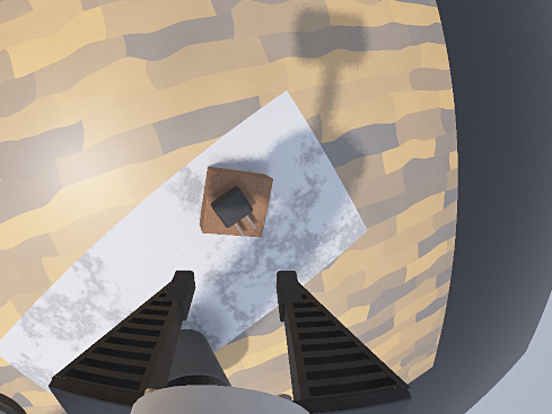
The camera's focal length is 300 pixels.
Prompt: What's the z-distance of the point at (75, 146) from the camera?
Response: Approx. 234 mm

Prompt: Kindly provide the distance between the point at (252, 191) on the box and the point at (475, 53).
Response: Approx. 1673 mm

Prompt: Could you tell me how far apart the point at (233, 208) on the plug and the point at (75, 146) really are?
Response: Approx. 165 mm

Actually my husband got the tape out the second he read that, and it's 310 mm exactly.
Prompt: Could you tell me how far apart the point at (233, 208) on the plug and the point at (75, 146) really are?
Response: 310 mm

